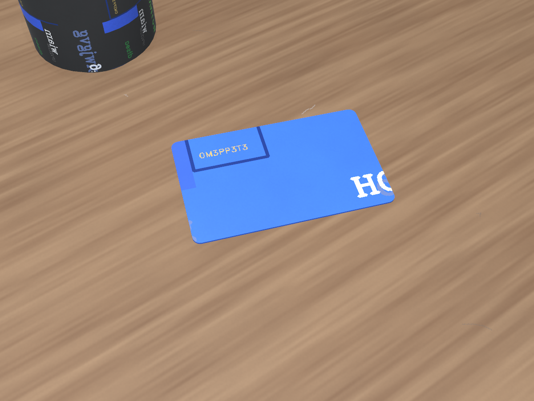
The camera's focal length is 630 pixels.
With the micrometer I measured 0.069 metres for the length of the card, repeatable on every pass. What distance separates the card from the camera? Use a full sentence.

Along the camera's viewing axis, the card is 0.217 metres out.

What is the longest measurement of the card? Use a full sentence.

The longest visible dimension of the card is 0.069 metres.

